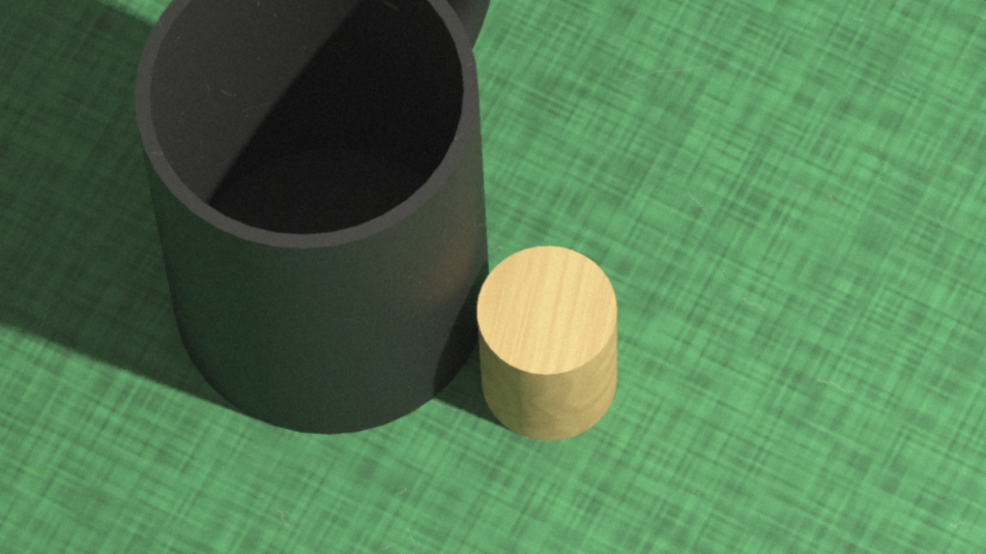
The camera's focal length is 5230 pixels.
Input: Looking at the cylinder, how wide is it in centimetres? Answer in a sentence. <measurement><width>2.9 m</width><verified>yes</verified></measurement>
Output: I think there's been a mix-up: it looks like 2.9 centimeters, not 2.9 m.
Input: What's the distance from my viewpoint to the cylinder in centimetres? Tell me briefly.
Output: Close to 110.9 centimeters.
